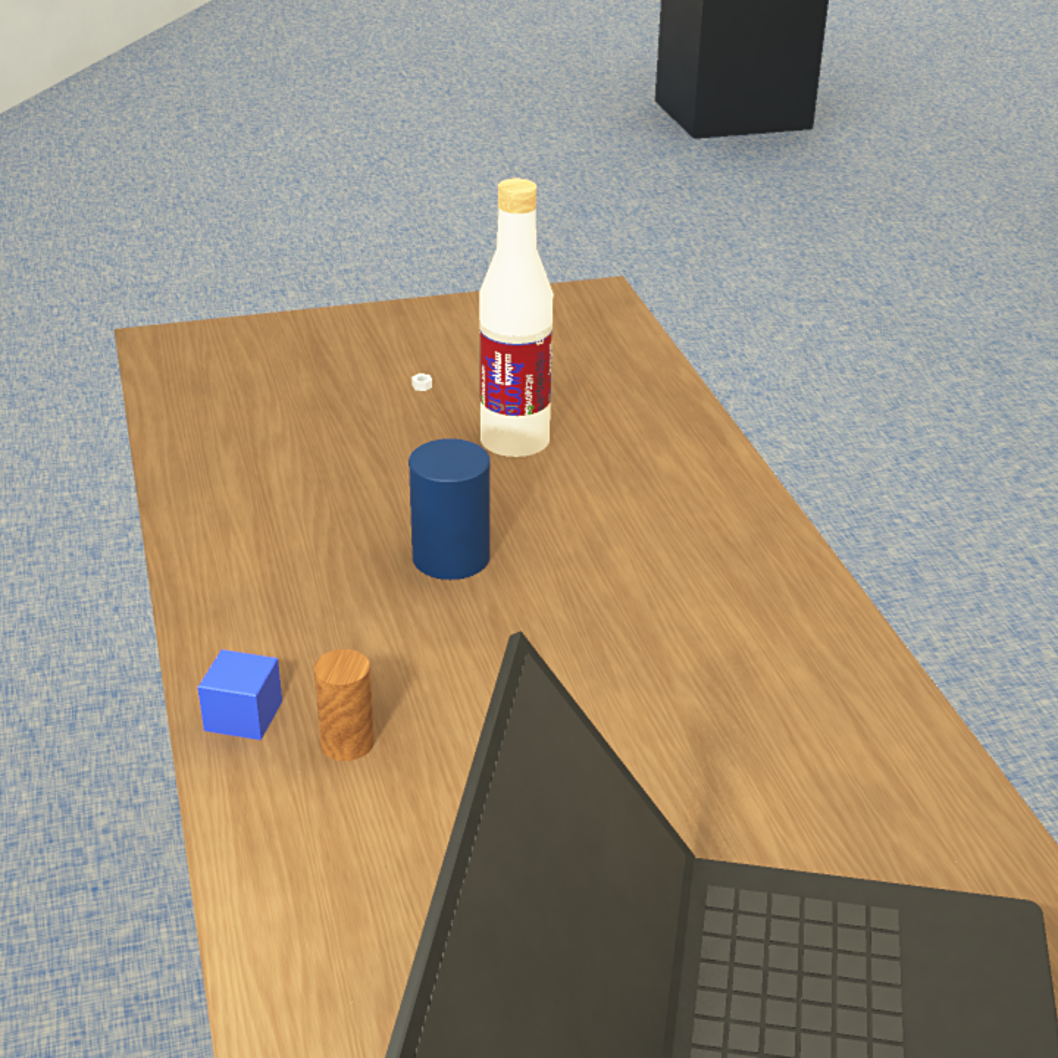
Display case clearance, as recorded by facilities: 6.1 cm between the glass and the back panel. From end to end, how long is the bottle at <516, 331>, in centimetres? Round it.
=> about 24 cm
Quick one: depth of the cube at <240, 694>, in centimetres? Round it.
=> about 97 cm
